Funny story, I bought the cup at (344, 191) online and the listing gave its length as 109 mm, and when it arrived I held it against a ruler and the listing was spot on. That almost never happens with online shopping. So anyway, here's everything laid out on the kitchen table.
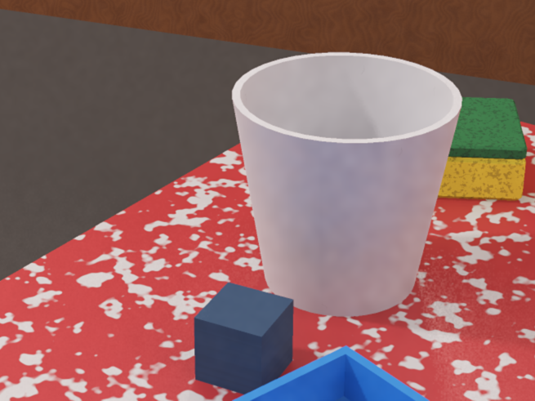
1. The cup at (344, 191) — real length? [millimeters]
109
